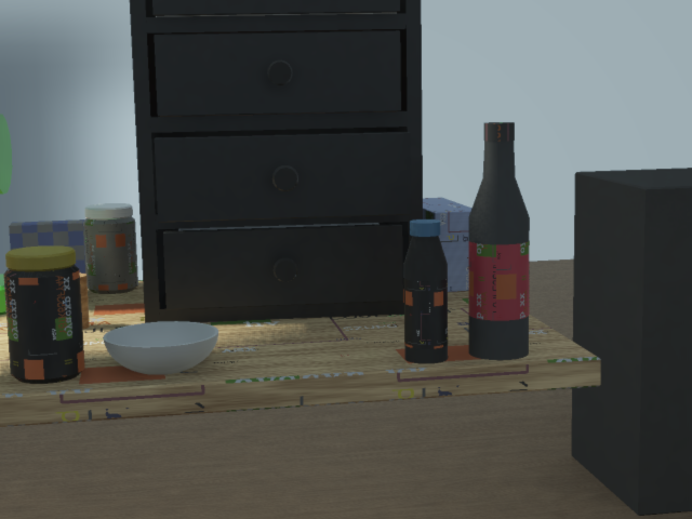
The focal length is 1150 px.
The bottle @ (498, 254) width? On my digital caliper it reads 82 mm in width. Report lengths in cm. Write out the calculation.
Real size = 8.2 cm (from the question)
There's nothing to calculate: the width is 8.2 cm.
